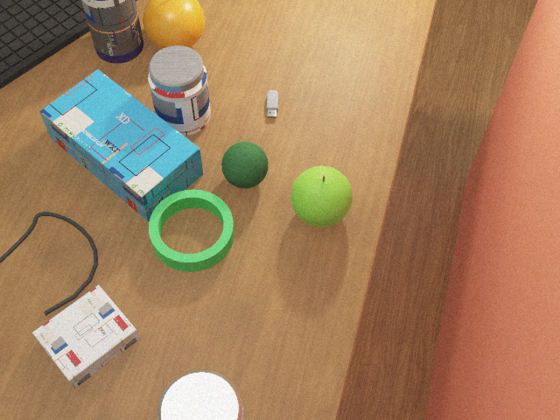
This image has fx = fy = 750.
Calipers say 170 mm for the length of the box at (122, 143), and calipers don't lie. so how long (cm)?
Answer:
17 centimetres
